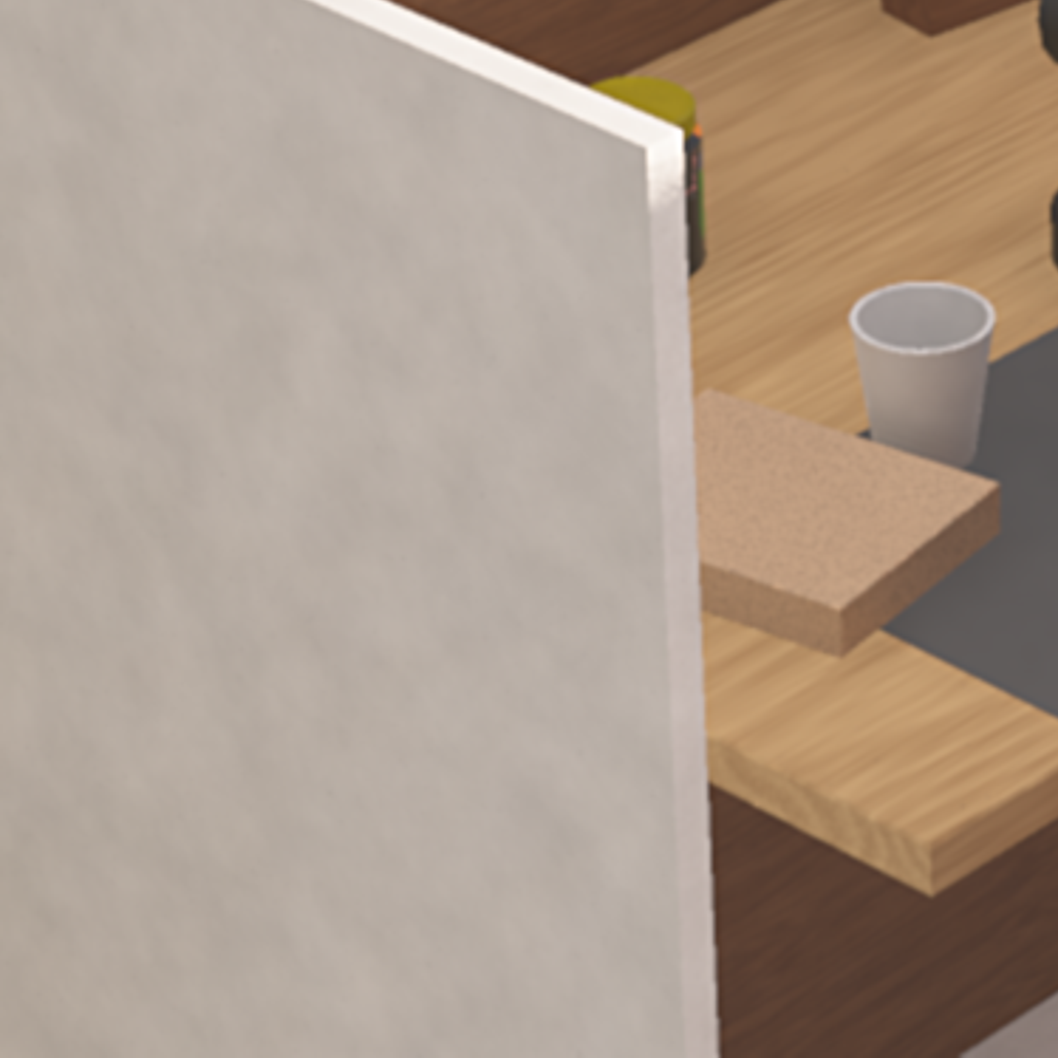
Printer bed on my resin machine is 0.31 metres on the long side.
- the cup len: 0.09 metres
